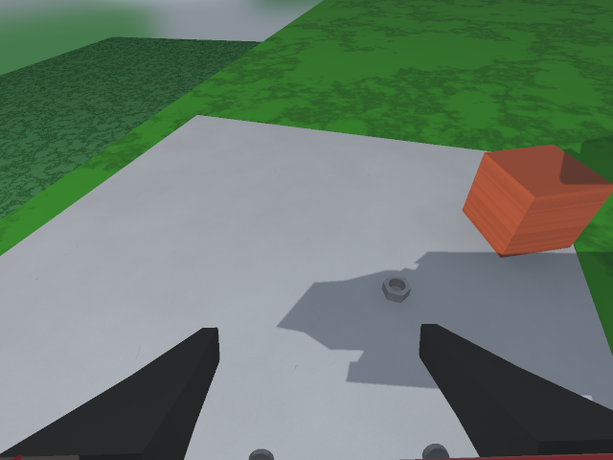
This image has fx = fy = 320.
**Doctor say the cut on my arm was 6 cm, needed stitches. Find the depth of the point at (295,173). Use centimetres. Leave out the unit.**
26.5

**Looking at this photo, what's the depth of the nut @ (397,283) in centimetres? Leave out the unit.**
17.6

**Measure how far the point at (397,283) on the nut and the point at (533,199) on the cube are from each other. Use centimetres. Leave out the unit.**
8

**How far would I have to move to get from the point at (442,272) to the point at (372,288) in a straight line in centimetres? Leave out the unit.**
4.3

